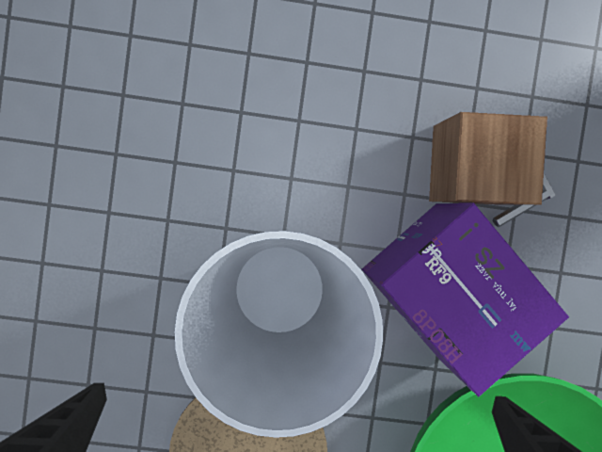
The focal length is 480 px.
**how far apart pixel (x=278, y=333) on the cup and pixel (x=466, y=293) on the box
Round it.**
5 in

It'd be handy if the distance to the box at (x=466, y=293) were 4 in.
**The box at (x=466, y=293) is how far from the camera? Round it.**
10 in

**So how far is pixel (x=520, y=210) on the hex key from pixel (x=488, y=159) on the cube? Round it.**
3 in

